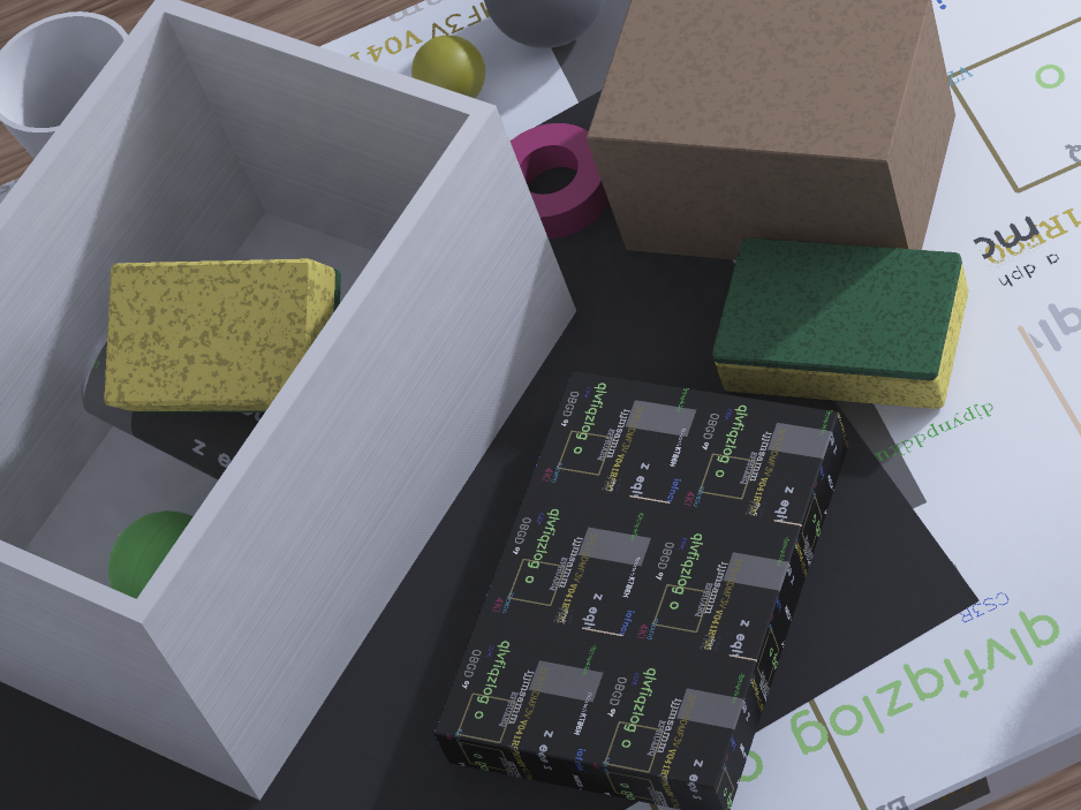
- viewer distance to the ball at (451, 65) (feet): 5.7
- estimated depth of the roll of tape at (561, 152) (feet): 5.6
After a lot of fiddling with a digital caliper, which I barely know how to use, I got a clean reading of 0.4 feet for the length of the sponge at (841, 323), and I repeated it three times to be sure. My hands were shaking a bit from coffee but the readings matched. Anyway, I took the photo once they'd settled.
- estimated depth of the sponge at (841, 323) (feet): 5.5
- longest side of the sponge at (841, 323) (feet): 0.4
